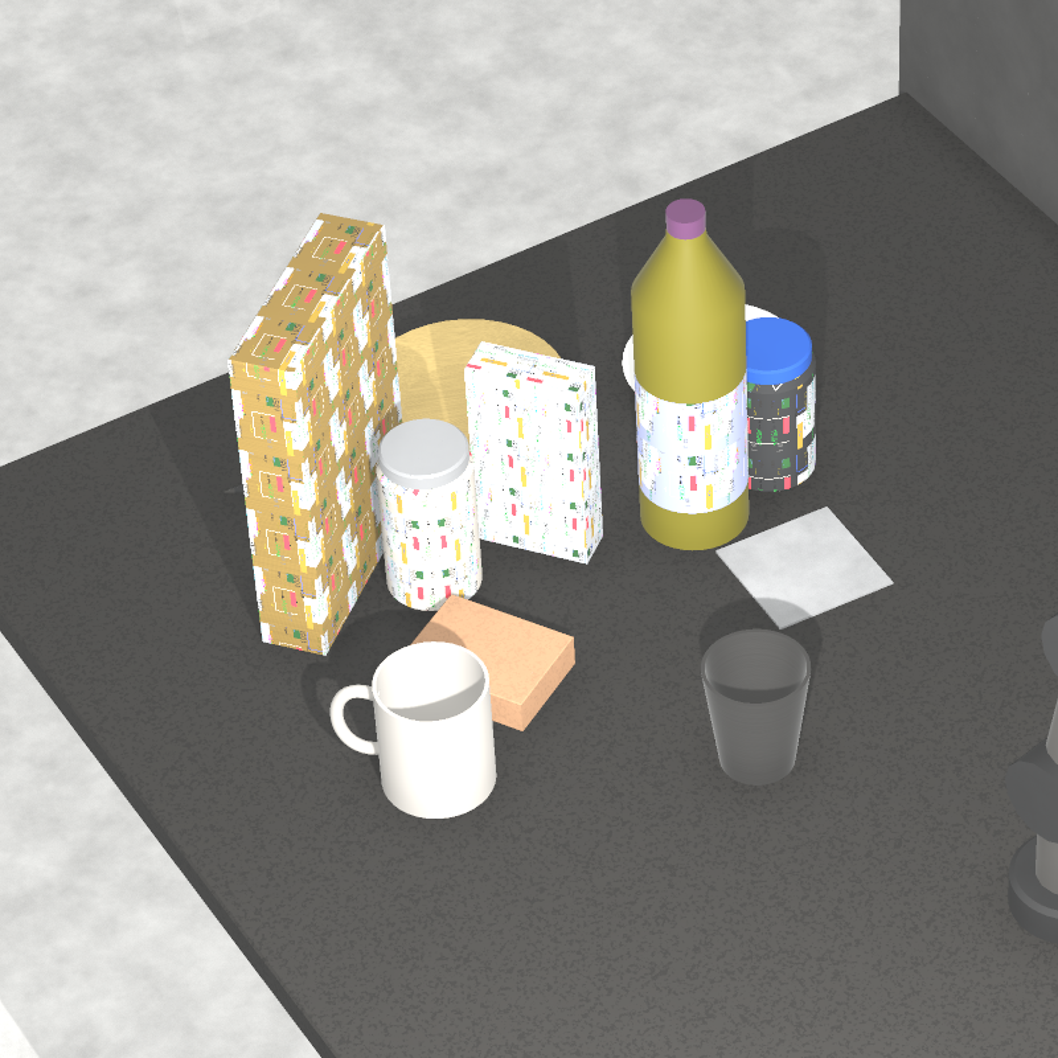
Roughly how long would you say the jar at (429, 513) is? 16 centimeters end to end.
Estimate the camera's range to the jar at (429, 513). Close to 336 centimeters.
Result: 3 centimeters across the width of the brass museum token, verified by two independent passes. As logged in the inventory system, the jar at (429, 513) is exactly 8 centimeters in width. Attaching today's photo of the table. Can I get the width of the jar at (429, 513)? You said it's 8 centimeters.
